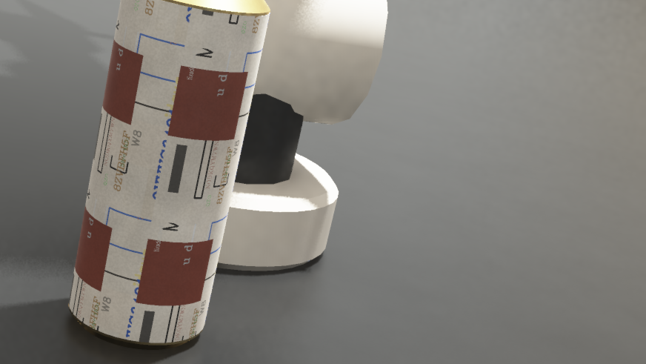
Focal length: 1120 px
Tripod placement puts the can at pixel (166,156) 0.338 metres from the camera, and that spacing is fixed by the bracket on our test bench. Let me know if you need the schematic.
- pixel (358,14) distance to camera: 0.439 metres
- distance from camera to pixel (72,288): 0.367 metres
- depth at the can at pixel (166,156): 0.338 metres
